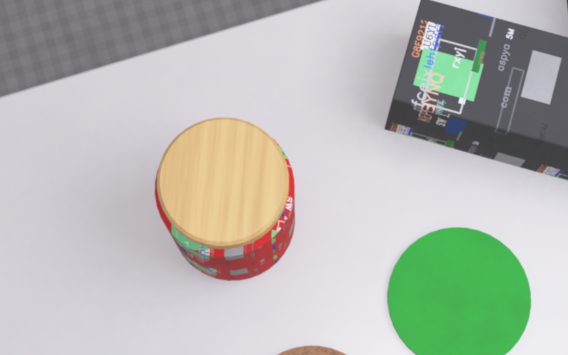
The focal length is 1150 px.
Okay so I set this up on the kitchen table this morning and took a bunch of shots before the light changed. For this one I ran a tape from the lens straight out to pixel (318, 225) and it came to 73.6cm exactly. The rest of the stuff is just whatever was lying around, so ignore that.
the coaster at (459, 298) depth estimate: 72cm
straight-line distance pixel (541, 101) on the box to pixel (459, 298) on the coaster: 13.4cm
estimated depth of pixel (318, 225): 73.6cm
